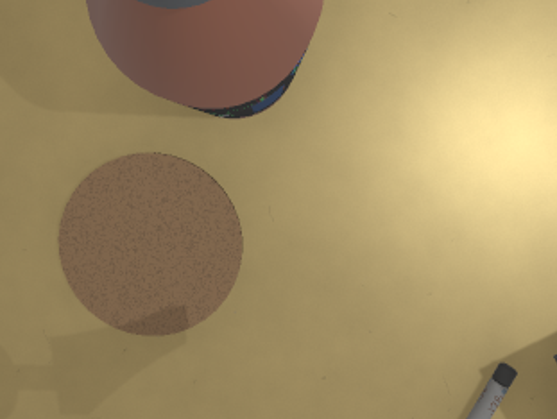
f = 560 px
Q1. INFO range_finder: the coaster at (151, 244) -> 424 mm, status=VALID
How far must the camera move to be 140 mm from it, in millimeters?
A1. 284

